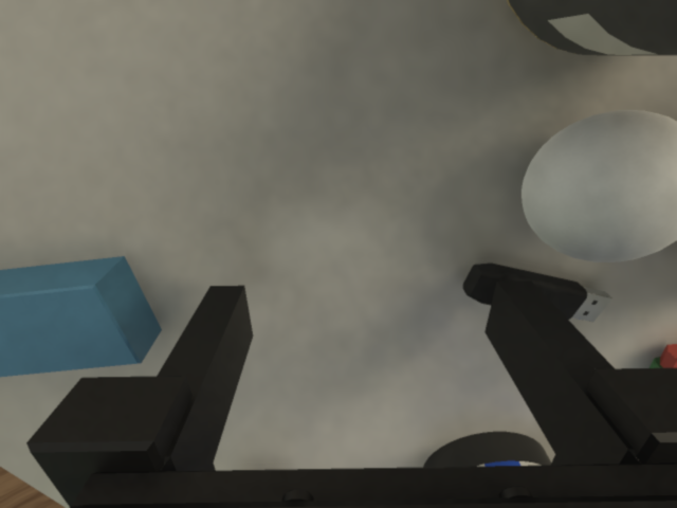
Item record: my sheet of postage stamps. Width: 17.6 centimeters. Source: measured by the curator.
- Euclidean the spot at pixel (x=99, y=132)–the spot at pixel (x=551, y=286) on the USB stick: 15.2 centimeters
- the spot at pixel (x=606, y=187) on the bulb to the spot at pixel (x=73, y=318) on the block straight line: 15.2 centimeters
